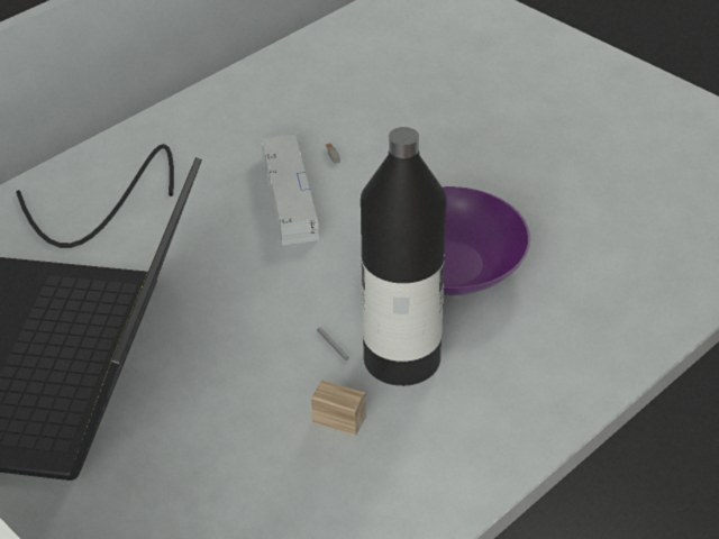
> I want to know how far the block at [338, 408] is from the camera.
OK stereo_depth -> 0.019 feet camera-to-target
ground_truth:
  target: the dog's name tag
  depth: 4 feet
0.019 feet can't be right. It looks like about 4.5 feet.
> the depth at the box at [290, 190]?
5.4 feet
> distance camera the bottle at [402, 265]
4.4 feet
